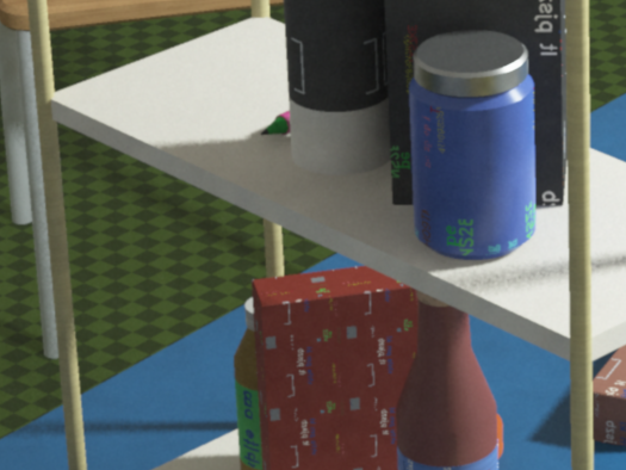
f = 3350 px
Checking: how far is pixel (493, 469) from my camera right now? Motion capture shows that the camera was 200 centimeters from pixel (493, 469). You said it's 200 centimeters.
